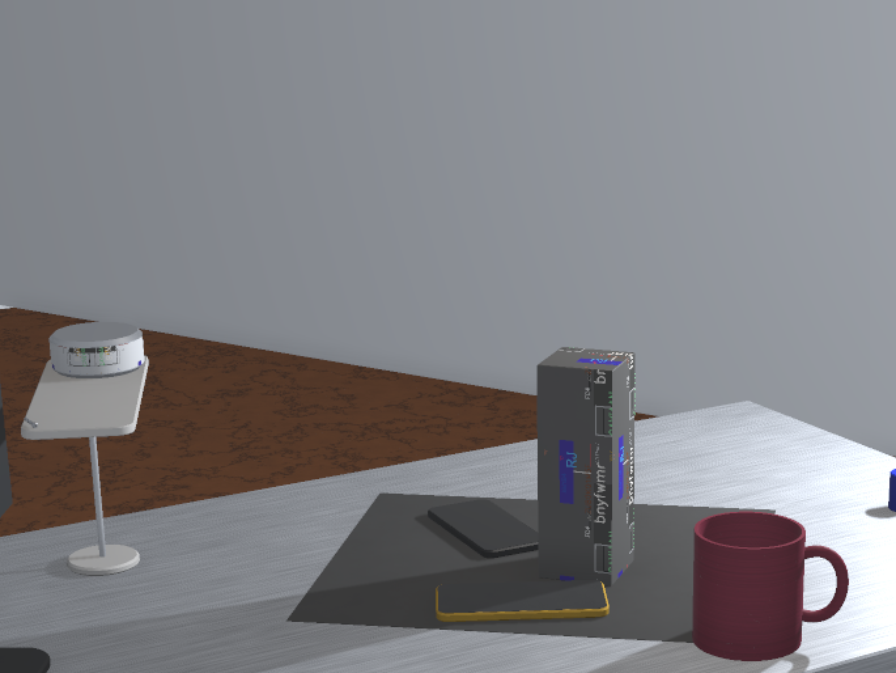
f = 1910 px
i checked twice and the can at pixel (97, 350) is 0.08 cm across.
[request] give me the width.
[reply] 0.08 cm can't be right. It looks like about 0.08 metres.
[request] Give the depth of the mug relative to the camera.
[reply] Maybe 1.54 metres.
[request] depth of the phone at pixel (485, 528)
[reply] About 1.84 metres.
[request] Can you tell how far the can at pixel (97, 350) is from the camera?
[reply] 1.75 metres or so.
